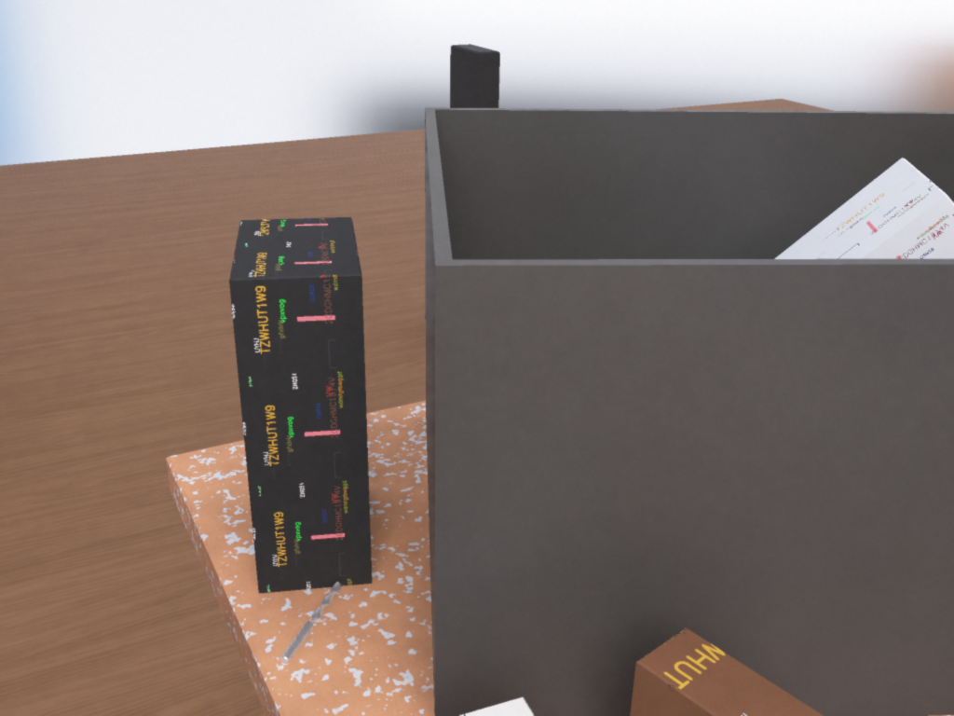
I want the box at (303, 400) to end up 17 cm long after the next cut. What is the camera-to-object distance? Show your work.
Actual size ≈ 19.8 cm
Edge pixels: (293, 219), (308, 589)
Size in the image = √((308 − 293)² + (589 − 219)²) = 370 px
Focal length ≈ 960 px
Depth = focal length × actual size ÷ size in the image = 960 × 19.8 ÷ 370 = 51.4 cm
